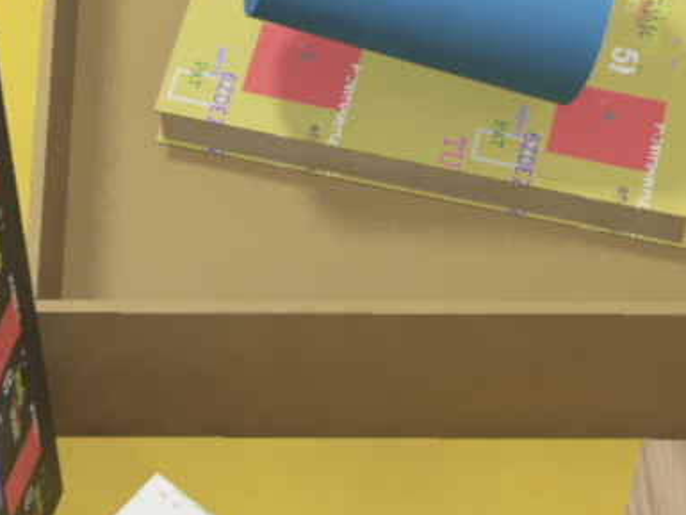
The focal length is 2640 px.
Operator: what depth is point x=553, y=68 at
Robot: 81.9 centimetres
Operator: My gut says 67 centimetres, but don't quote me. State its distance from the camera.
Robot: 81.9 centimetres
